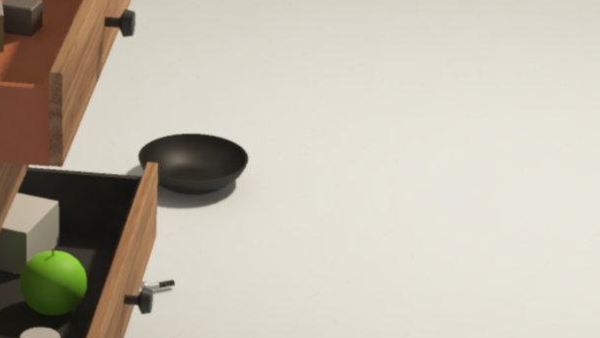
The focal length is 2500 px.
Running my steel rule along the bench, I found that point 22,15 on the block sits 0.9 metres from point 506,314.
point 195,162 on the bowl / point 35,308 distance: 0.8 metres
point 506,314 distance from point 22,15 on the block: 0.9 metres
